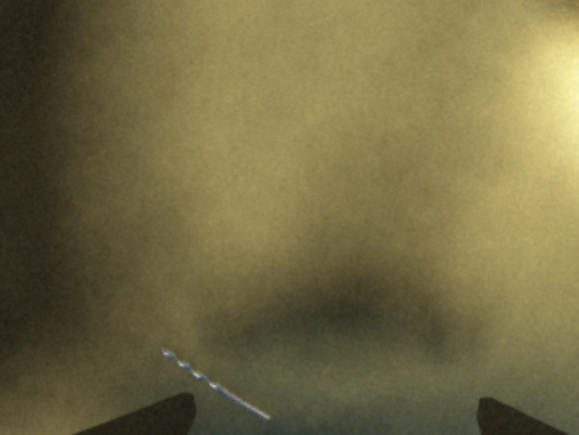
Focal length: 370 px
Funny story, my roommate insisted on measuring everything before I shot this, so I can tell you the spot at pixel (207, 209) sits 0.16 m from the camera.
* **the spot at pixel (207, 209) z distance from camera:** 0.16 m
